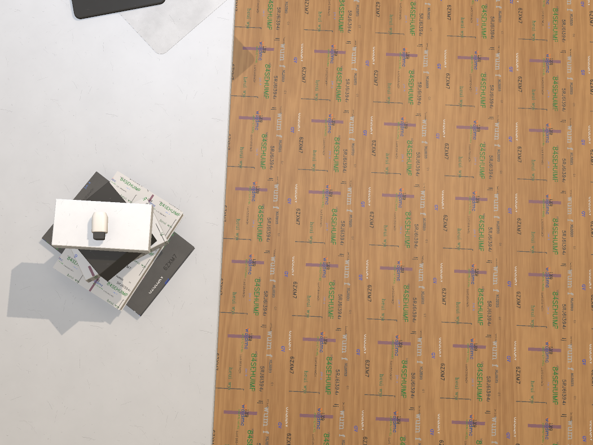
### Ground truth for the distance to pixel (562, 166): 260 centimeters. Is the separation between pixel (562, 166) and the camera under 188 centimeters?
no

